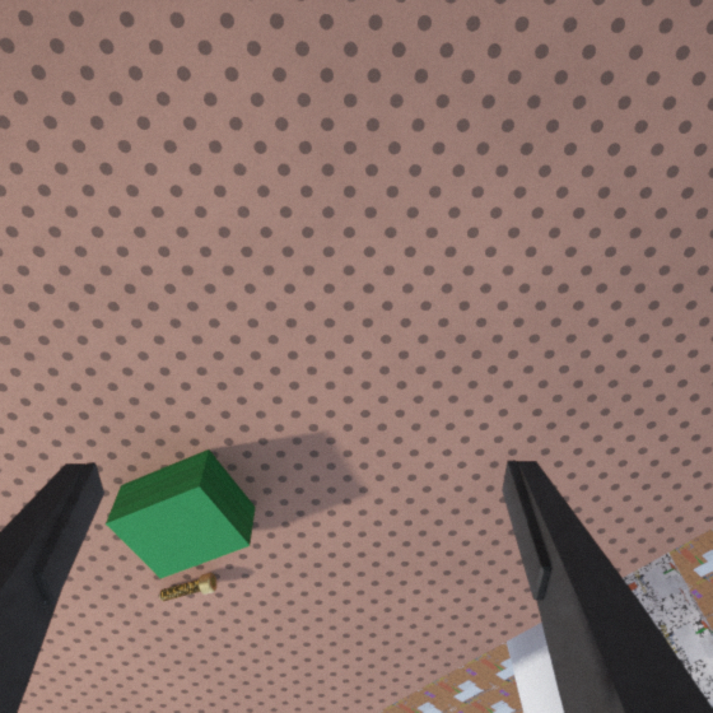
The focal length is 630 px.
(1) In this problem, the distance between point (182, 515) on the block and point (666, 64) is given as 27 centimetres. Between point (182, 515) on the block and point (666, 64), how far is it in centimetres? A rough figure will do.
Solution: 27 centimetres.
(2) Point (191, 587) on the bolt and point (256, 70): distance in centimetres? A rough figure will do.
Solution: 27 centimetres.
